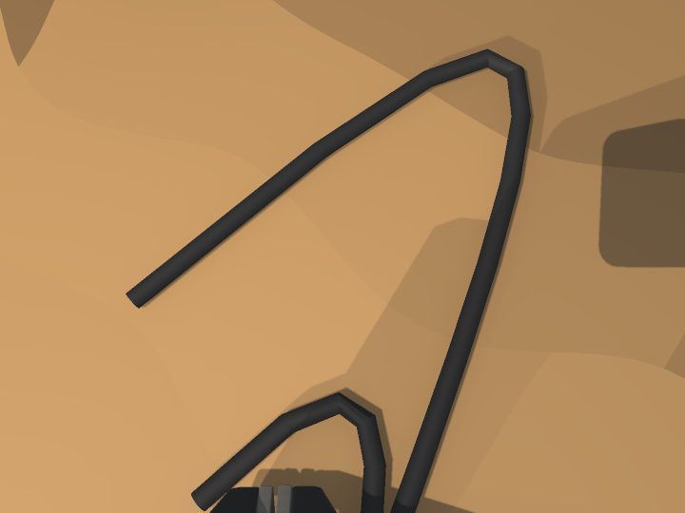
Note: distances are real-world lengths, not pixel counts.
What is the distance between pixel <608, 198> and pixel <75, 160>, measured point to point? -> 12.2 cm
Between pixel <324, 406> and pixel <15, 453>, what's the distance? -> 6.2 cm
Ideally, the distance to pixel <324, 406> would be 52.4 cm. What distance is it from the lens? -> 11.3 cm
